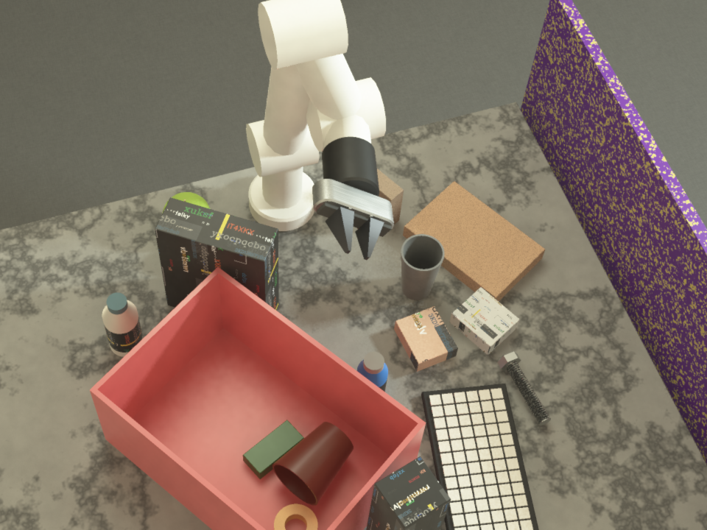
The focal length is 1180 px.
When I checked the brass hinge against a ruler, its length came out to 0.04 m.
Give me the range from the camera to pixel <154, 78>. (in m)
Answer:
About 3.05 m
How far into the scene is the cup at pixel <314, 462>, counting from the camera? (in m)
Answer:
About 1.66 m
